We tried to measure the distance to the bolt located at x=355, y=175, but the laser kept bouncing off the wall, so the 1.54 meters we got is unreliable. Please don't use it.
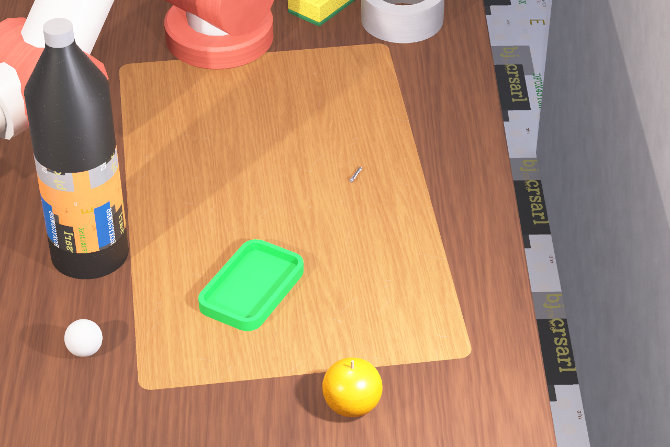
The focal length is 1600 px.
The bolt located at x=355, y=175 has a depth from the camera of 1.91 meters.
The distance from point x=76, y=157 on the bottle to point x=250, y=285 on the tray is 0.25 meters.
